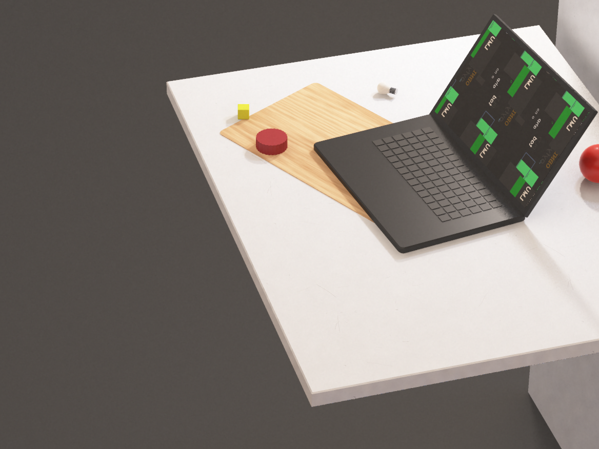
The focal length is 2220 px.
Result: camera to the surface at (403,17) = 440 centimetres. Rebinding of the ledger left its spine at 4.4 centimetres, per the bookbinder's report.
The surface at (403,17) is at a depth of 440 centimetres.
